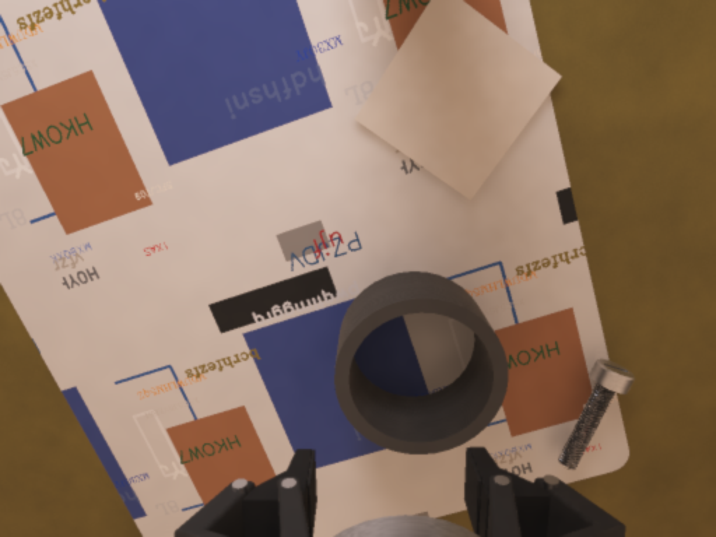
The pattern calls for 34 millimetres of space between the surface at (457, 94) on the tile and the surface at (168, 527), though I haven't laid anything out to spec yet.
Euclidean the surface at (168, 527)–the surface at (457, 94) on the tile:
344 millimetres
